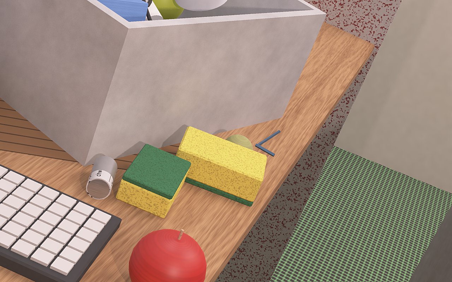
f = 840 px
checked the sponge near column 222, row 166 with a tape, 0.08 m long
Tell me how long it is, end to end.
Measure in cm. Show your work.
True size = 8.0 cm (given)
Answer: 8.0 cm
